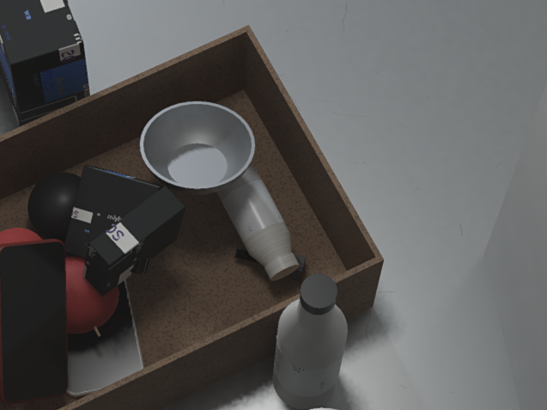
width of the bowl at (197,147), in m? About 0.1m.
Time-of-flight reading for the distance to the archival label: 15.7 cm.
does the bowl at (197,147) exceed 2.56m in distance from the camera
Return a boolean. False
